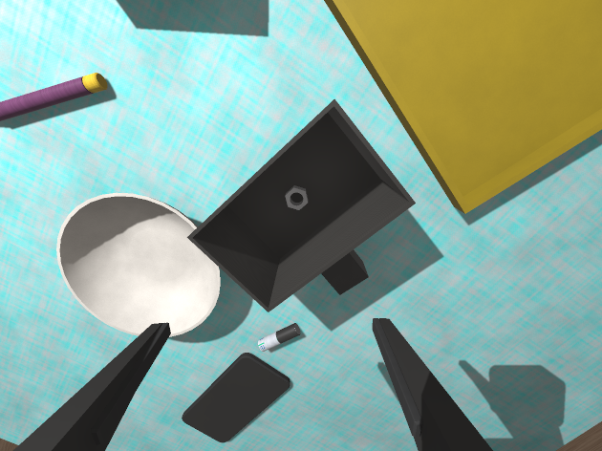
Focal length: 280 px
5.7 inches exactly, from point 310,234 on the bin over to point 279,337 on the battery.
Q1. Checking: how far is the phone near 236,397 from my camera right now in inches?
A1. 16 inches

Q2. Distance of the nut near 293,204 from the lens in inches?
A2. 11.8 inches

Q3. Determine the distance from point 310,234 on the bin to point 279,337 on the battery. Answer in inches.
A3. 5.7 inches

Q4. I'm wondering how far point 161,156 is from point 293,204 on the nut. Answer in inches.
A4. 5.9 inches

